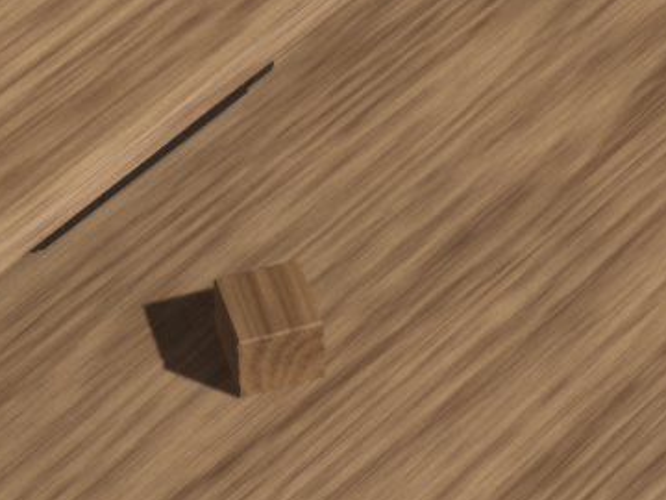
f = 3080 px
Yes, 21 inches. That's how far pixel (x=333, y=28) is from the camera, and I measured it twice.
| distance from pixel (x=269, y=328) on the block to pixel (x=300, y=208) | 1.6 inches |
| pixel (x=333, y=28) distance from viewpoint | 21 inches |
